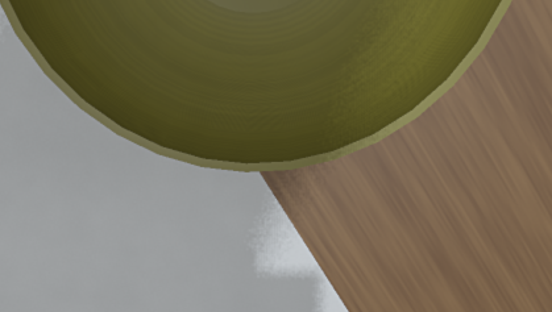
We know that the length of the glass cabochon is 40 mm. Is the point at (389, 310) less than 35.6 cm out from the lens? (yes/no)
yes
